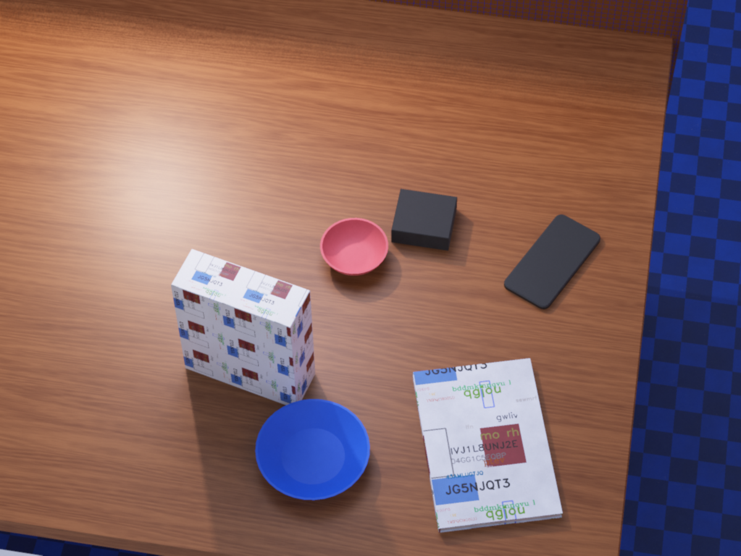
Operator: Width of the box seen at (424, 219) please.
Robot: 0.3 ft.
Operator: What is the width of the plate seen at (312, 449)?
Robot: 0.5 ft.
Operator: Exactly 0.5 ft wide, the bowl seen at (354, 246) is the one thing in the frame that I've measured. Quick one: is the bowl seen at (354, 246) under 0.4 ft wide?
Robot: No.
